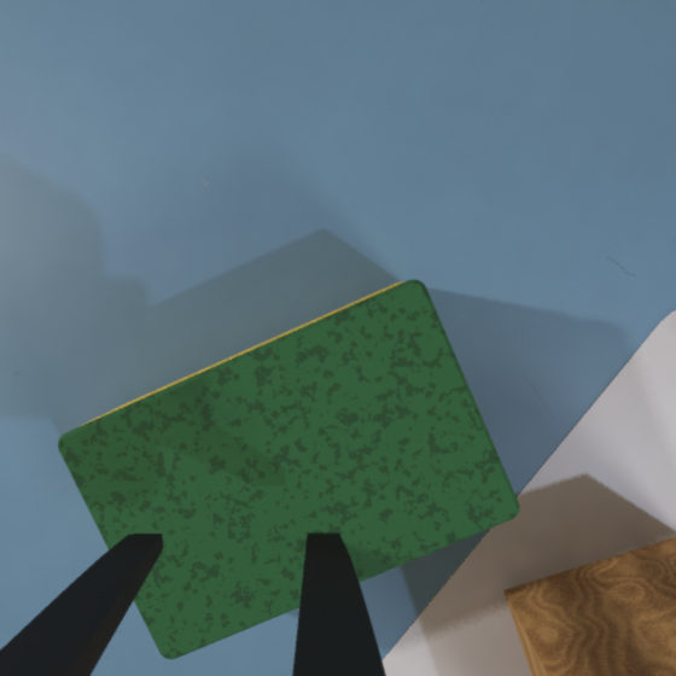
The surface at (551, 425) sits 0.16 meters from the camera.
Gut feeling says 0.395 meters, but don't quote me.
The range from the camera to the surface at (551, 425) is 0.16 meters.
